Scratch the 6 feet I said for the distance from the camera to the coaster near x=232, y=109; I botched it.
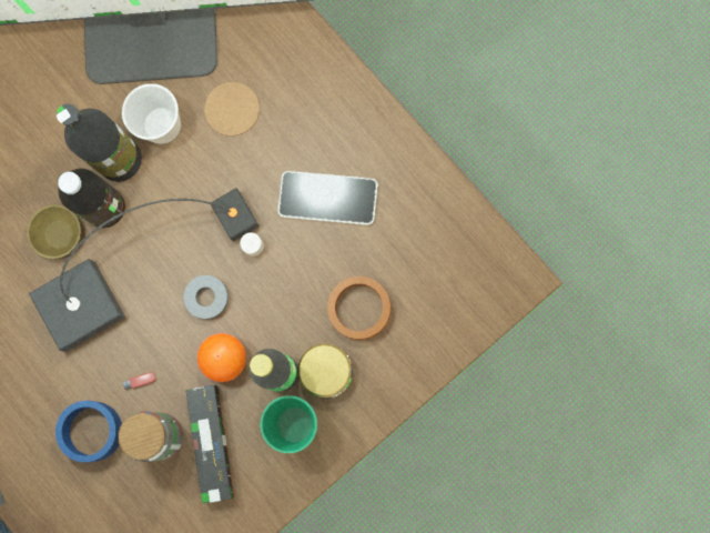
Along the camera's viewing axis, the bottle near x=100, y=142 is 6 feet out.
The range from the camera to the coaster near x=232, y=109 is 7 feet.
